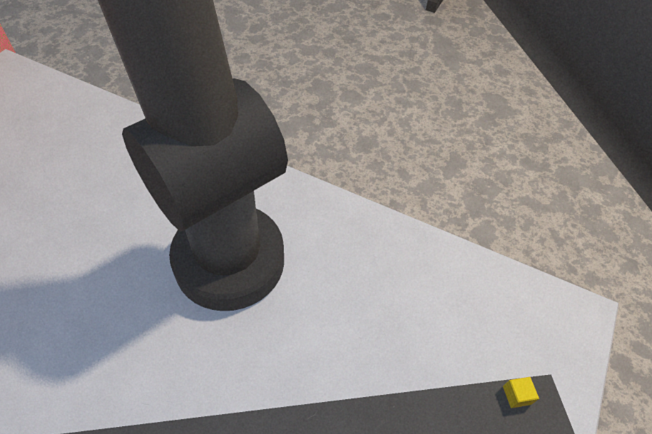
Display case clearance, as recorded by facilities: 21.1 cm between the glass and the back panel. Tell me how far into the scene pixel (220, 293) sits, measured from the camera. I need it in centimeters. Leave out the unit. 50.6
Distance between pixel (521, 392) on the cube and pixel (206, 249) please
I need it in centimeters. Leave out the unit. 32.5
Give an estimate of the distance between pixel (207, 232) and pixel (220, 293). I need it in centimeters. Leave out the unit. 8.1
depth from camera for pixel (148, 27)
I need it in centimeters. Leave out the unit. 31
